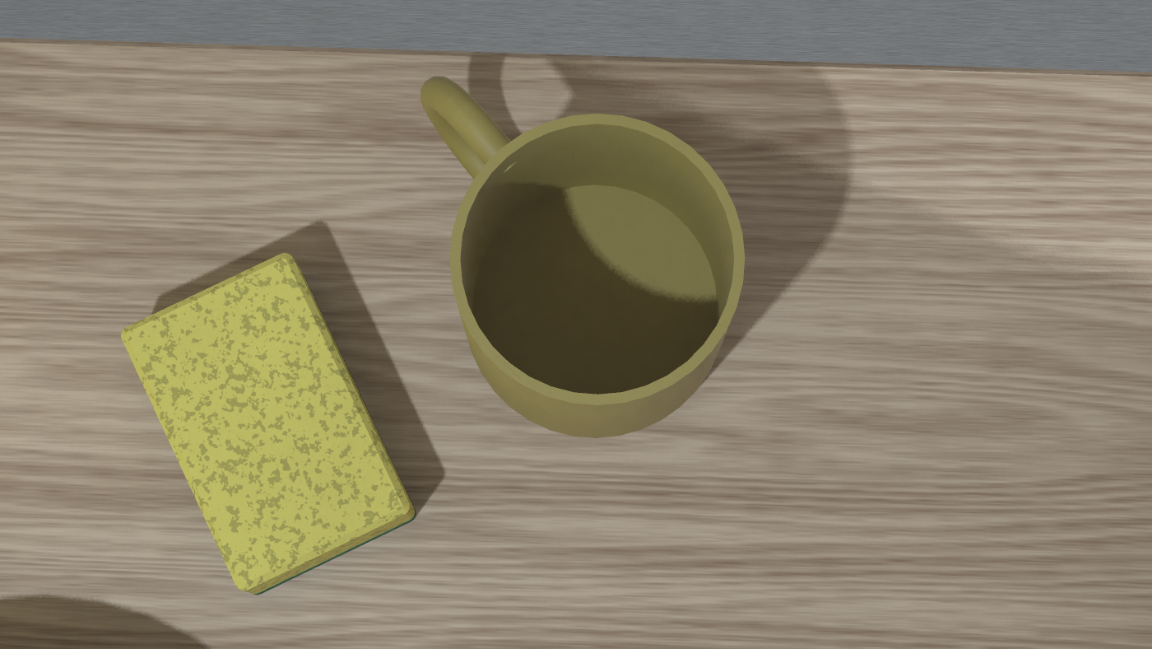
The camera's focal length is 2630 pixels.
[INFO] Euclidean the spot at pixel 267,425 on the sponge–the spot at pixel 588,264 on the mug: 11.4 centimetres
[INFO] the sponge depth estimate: 78.4 centimetres
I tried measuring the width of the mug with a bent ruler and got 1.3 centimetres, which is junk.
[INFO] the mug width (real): 8.1 centimetres
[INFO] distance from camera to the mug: 82.2 centimetres
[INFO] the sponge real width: 5.7 centimetres
